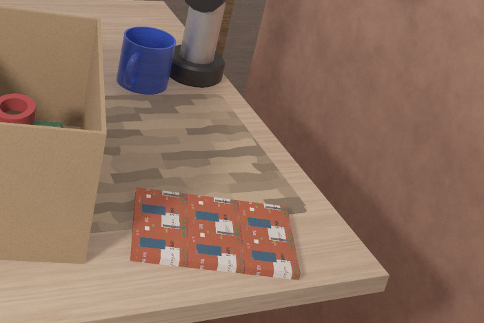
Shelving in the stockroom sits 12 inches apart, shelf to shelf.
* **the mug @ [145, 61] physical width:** 3 inches
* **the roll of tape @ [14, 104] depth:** 42 inches
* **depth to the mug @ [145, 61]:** 53 inches
